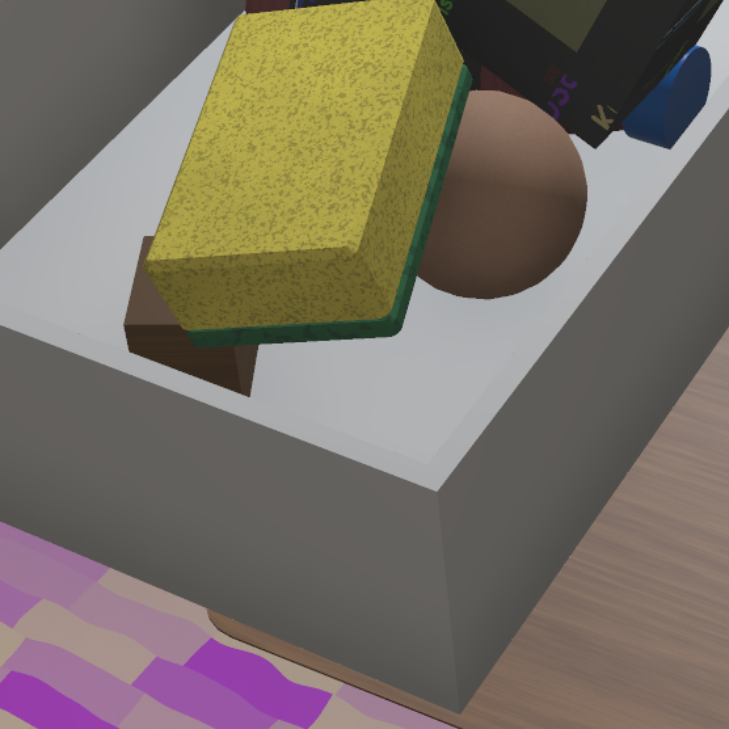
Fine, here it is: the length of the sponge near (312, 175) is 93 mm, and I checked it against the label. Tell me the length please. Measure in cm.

That's given as 9.3 centimetres.

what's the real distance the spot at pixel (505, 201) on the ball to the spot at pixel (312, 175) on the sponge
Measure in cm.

It comes to 6 centimetres.

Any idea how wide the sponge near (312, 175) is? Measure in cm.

6.3 centimetres wide.

